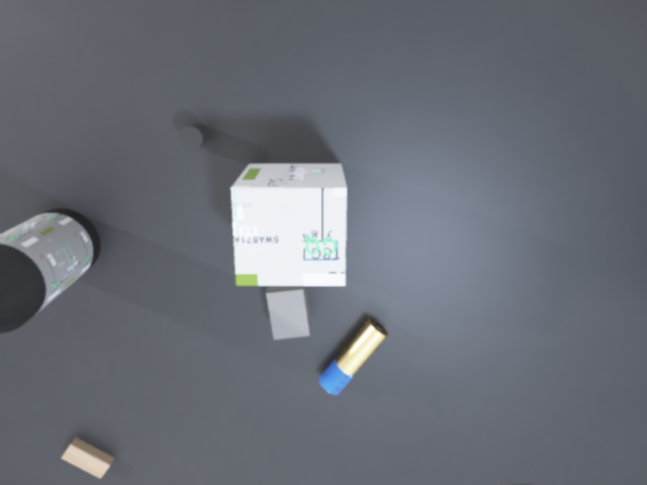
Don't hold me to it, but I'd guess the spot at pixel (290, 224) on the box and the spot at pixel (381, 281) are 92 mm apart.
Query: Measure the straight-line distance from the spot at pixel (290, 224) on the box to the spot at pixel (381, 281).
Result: ~135 mm
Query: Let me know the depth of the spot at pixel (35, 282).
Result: ~325 mm
